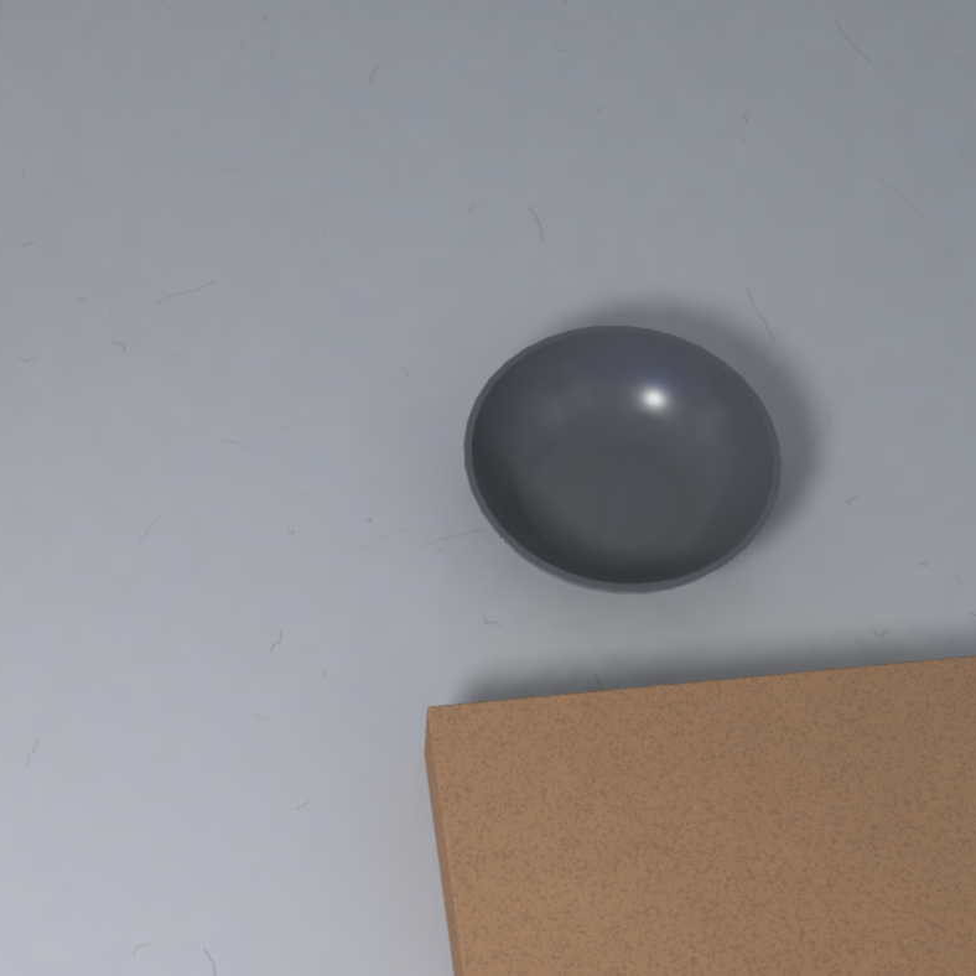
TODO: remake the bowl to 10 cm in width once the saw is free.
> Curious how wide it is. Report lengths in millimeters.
124 millimeters.
